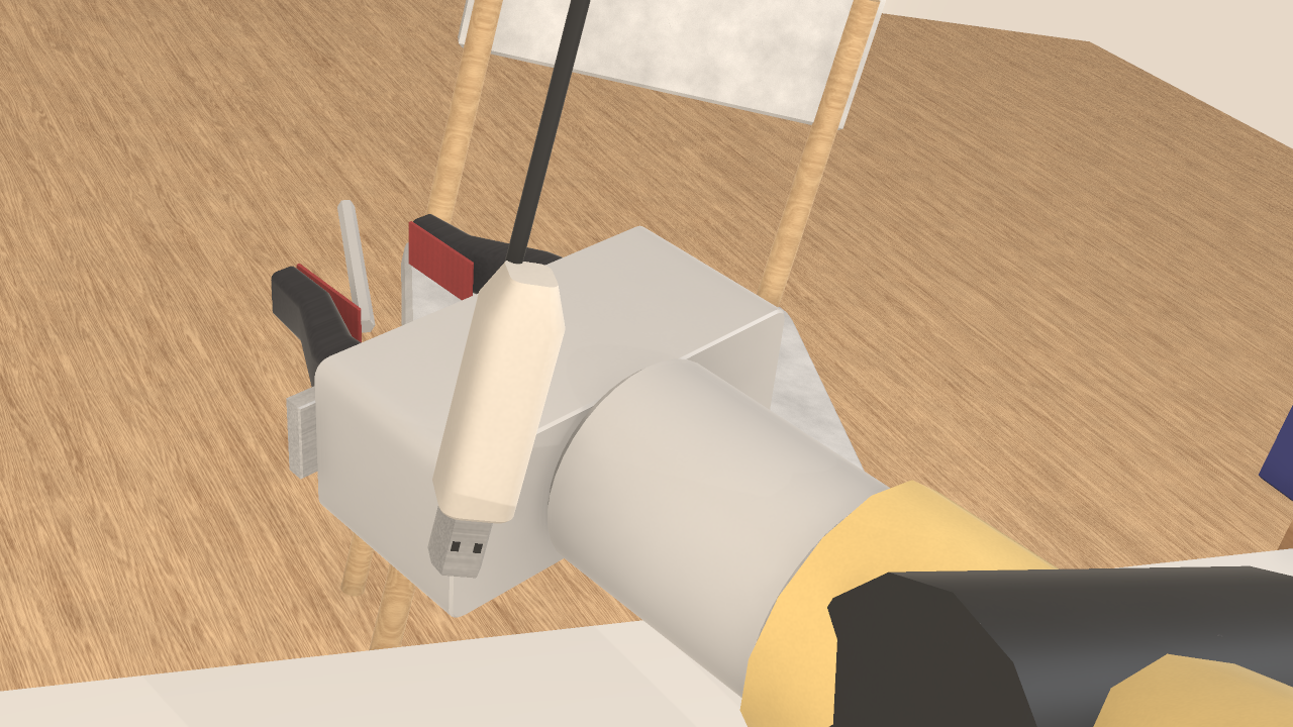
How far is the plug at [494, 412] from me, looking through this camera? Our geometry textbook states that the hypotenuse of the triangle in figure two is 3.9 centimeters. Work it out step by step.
Actual size ≈ 1.4 cm
Edge pixels: (449, 409), (536, 431)
Size in pixels = sqrt((536 - 449)^2 + (431 - 409)^2) = 90 px
Focal length ≈ 1680 px
Depth = focal length * actual size / size in pixels = 1680 * 1.4 / 90 = 26.1 cm
